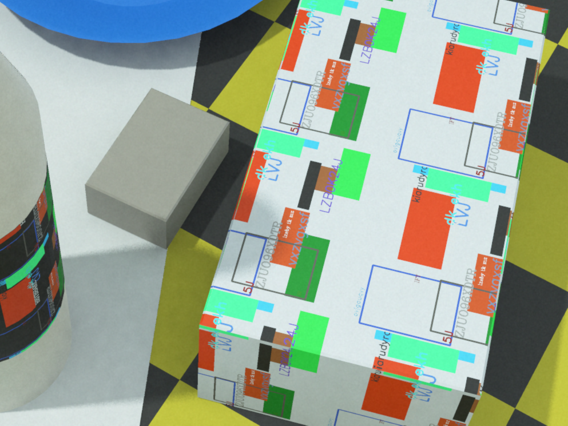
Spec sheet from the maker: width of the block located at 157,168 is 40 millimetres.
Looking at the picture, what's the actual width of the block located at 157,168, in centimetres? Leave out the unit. 4
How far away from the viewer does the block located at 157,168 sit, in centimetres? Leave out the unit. 53.2
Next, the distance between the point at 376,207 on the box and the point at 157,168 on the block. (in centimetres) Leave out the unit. 9.5
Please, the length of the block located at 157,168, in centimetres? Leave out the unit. 5.6
